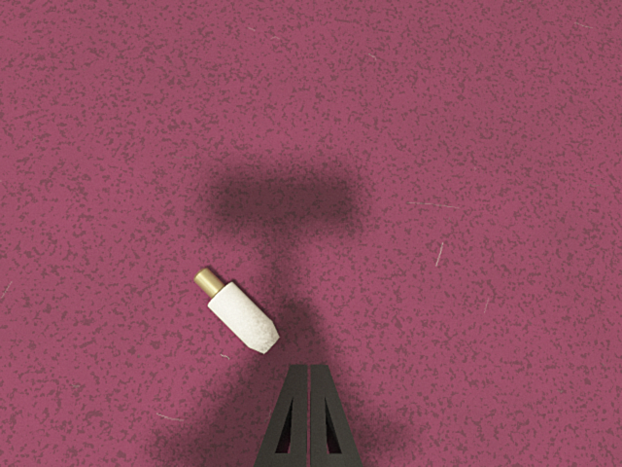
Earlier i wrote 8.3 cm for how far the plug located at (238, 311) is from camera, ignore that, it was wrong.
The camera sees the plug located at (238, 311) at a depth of 16.1 cm.
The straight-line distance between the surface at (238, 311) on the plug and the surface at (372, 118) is 12.5 cm.
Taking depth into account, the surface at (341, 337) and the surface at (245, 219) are 7.4 cm apart.
